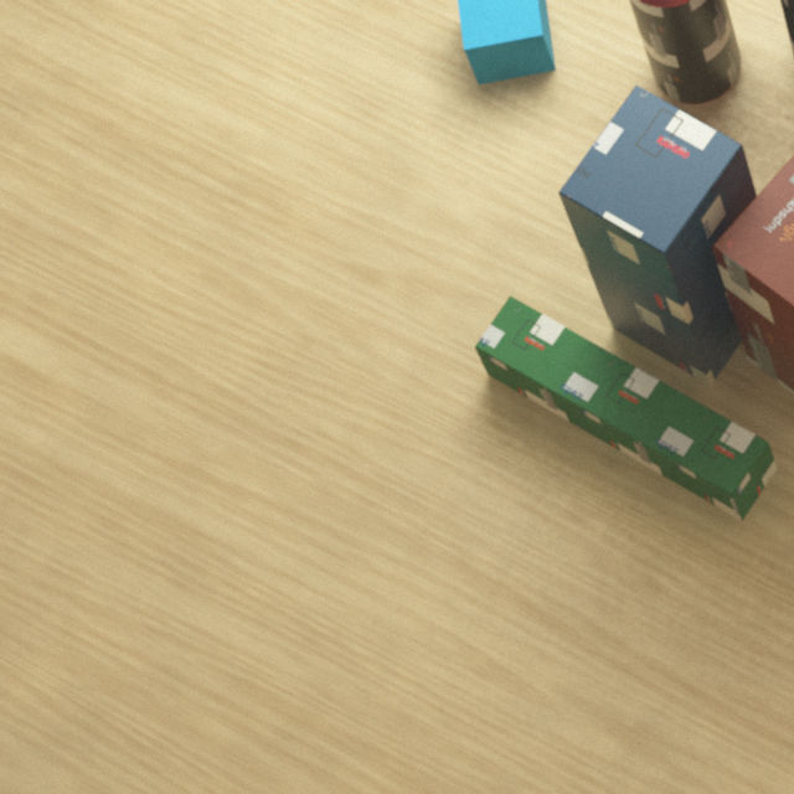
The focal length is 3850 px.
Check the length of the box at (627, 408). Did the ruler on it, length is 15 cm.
The stated value is 15 cm.

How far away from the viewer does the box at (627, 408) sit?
The camera is 178 cm from the box at (627, 408).

